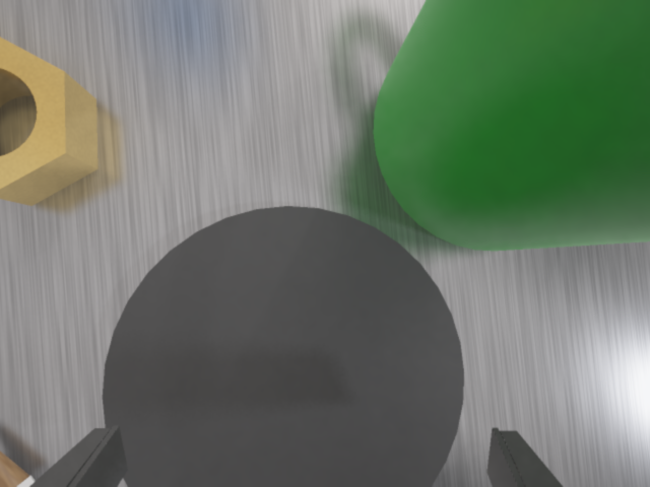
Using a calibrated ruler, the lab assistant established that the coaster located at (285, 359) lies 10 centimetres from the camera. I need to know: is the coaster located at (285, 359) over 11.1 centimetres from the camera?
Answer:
No
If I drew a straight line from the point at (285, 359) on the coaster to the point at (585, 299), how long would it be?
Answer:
7.8 centimetres
